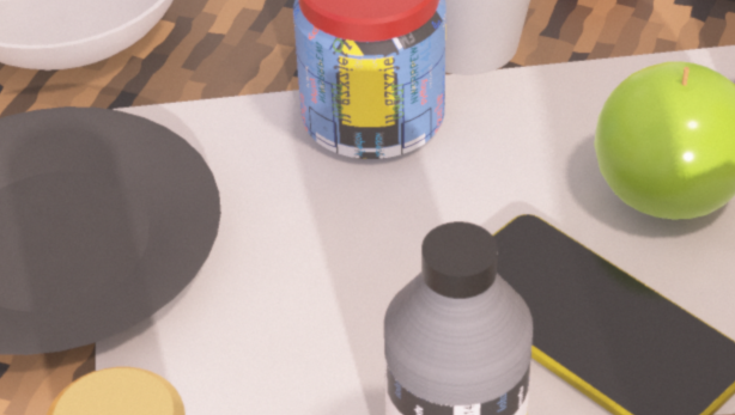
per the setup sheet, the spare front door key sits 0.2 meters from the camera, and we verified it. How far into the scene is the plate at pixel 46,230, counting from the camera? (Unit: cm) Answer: 83.2
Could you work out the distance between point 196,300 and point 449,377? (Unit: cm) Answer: 21.3
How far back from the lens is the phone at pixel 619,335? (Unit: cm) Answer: 76.4
